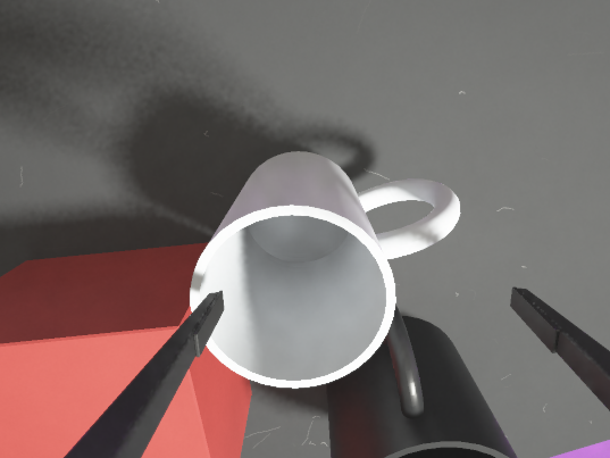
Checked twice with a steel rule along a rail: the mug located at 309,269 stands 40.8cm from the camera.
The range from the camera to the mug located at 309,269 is 40.8cm.
